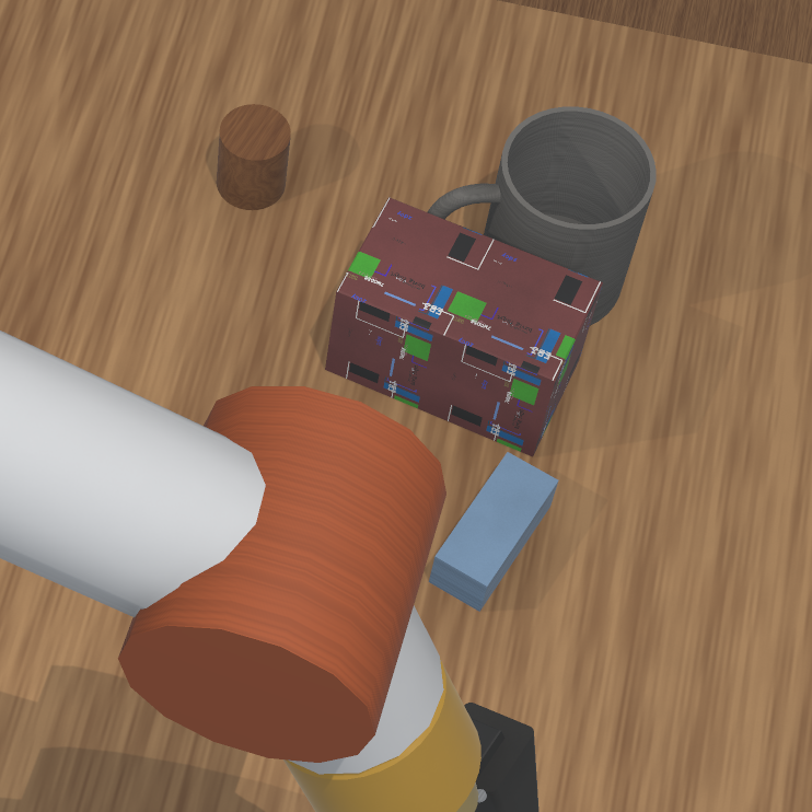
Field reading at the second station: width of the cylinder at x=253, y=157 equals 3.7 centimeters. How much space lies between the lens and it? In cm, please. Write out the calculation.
Actual size = 3.7 cm (as stated)
Edges: (218, 153), (287, 160)
Size in the image = sqrt((287 - 218)**2 + (160 - 153)**2) = 69 px
Focal length ~ 2390 px
Depth = focal length * actual size / size in the image = 2390 * 3.7 / 69 = 128.2 cm
